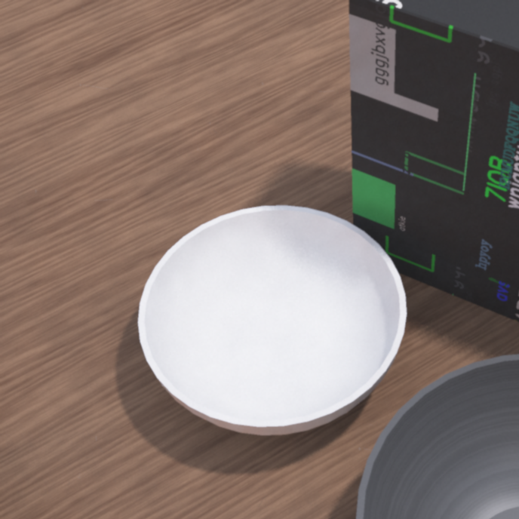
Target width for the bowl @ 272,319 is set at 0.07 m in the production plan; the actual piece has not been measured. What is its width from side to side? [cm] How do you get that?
Distance ≈ 55.5 cm
Endpoints: (148, 361), (399, 277)
Span in pixels = √((399 - 148)² + (361 - 277)²) = 265 px
Focal length ≈ 1140 px
Physical span = distance · span in pixels / focal length = 55.5 · 265 / 1140 = 12.9 cm
